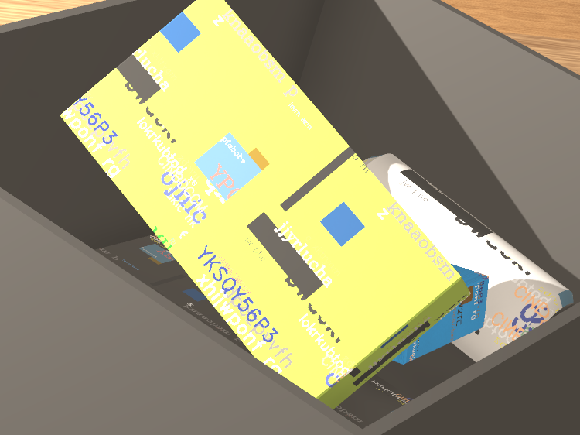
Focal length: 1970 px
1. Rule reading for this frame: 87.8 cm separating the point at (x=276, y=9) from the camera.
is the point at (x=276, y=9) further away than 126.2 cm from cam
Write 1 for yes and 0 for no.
0
